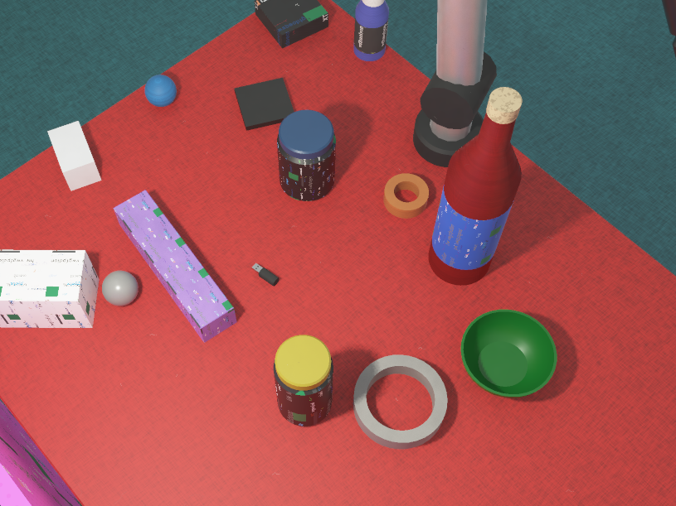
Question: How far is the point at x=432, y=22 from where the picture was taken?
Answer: 2101mm

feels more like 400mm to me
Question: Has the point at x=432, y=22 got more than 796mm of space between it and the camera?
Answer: Yes

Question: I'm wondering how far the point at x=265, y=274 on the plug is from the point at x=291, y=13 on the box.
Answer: 411mm

